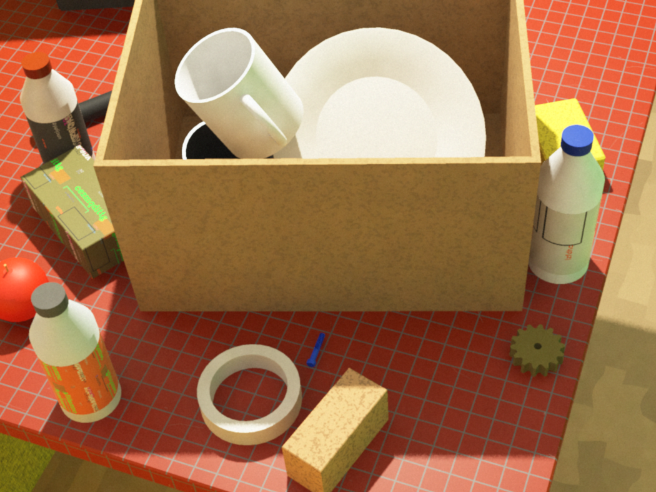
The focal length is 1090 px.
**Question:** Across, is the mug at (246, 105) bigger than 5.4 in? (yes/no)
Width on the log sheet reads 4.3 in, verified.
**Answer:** no

